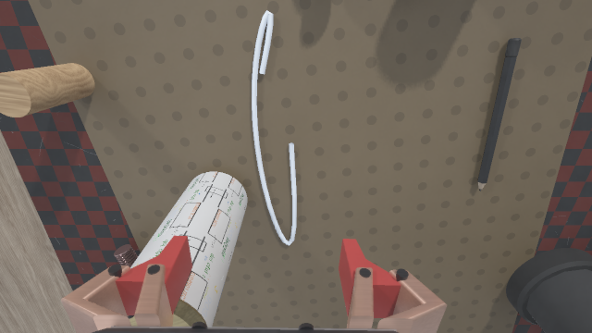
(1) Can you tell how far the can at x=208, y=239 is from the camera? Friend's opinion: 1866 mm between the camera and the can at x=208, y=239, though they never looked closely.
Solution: 175 mm
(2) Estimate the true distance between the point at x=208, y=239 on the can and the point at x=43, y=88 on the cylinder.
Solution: 135 mm
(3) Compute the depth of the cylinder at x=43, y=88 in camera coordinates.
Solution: 175 mm
